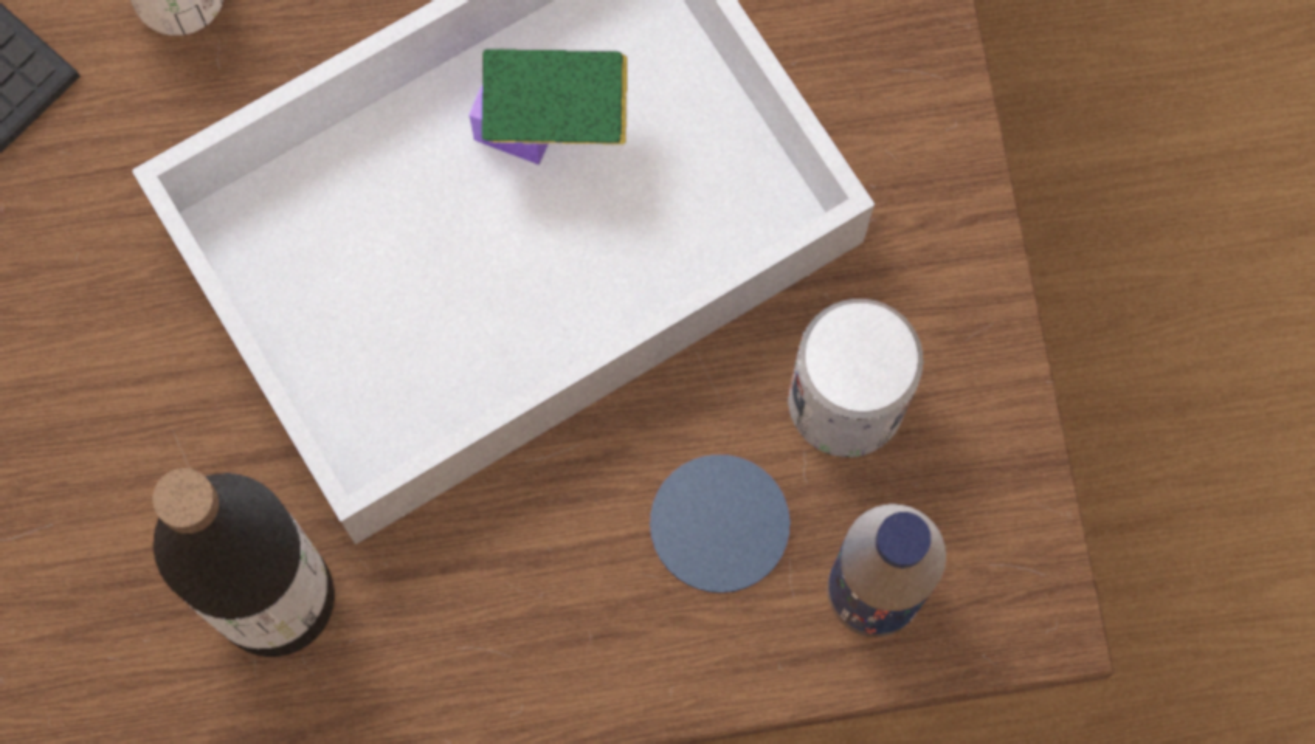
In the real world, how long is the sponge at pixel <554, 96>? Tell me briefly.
Roughly 0.09 metres at its longest.
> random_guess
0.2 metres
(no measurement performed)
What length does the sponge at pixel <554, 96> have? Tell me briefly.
close to 0.09 metres
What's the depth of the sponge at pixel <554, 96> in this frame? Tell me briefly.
Its depth is about 1.45 metres.
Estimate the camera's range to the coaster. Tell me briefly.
The coaster sits about 1.47 metres away.
